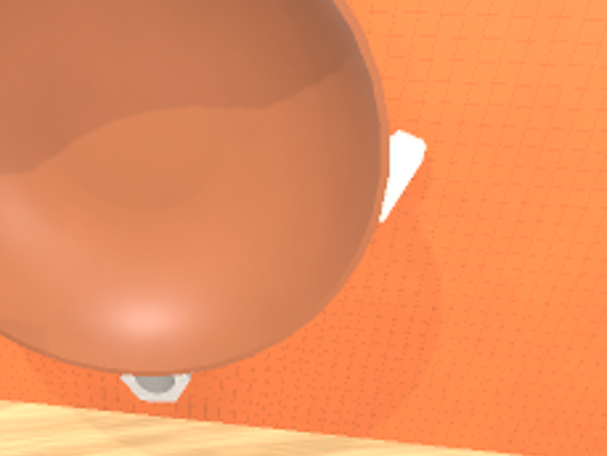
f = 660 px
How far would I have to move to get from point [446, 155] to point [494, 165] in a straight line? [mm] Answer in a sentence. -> The vector from point [446, 155] to point [494, 165] has a length of 20 mm.
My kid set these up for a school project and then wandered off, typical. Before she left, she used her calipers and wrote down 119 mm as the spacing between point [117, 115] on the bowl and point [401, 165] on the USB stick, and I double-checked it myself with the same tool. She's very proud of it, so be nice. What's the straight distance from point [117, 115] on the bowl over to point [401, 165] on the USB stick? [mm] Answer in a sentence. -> The straight-line distance between point [117, 115] on the bowl and point [401, 165] on the USB stick is 119 mm.
